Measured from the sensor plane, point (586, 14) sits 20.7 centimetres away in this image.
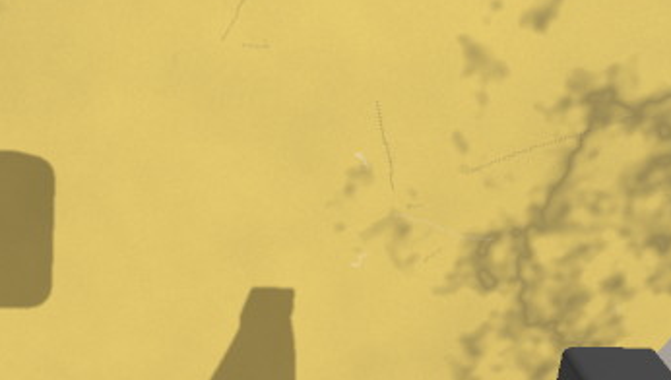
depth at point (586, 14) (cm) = 20.7
